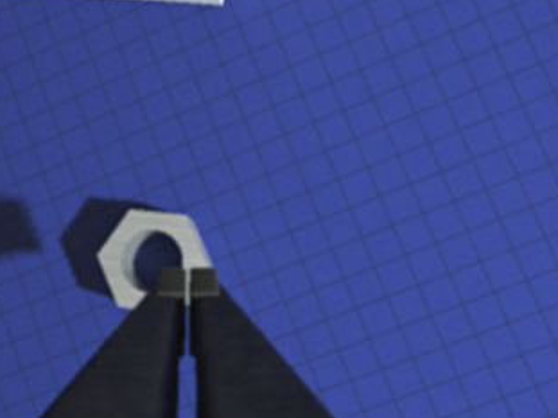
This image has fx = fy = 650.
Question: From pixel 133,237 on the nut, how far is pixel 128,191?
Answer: About 2.4 centimeters.

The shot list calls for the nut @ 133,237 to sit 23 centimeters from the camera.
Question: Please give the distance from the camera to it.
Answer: About 21.3 centimeters.

